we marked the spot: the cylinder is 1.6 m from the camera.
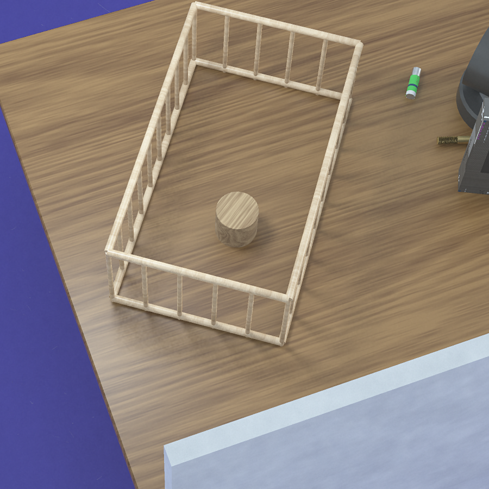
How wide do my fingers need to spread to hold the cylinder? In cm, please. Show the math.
Depth = 160.0 cm (from the question)
Opposite edges: (216, 218), (257, 220)
Apparent size = sqrt((257 - 216)^2 + (220 - 218)^2) = 41 px
Focal length: about 1380 px
Real size = depth * apparent size / focal length = 160.0 * 41 / 1380 = 4.8 cm
